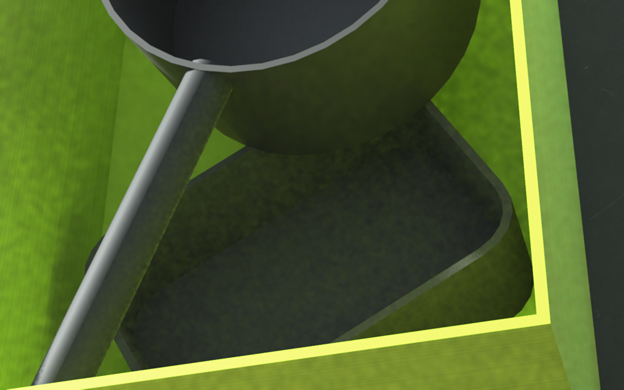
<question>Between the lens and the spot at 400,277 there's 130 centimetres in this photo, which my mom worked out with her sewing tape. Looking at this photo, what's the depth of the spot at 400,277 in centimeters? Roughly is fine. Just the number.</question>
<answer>130</answer>
